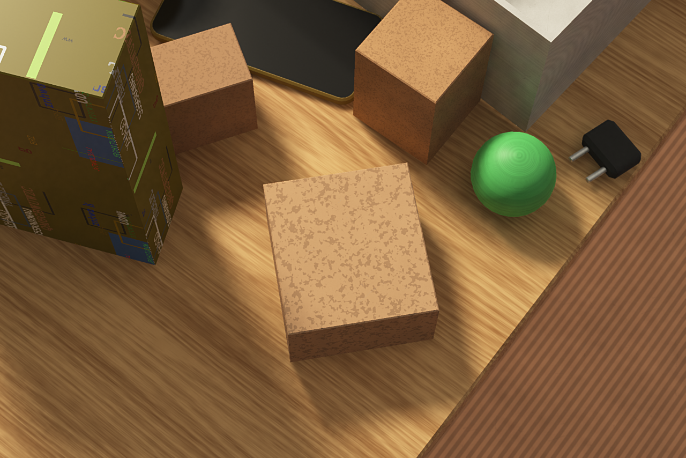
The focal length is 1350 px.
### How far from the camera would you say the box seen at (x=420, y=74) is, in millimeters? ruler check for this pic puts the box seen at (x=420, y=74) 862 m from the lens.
I think there's been a mix-up: it looks like 862 mm, not 862 m.

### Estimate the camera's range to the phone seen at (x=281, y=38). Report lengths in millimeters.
966 mm

